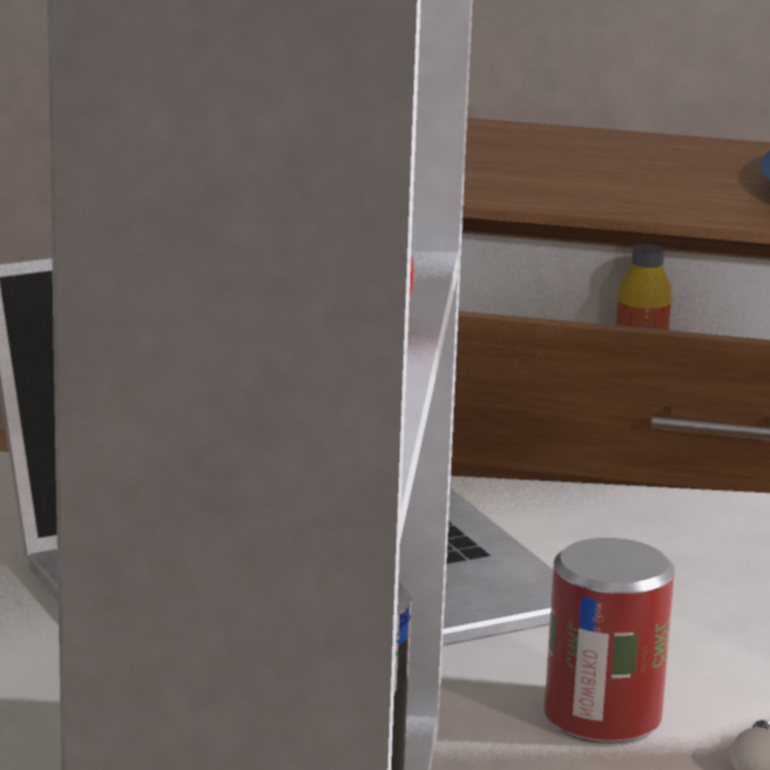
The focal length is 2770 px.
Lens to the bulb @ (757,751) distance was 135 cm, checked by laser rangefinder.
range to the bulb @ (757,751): 135 cm
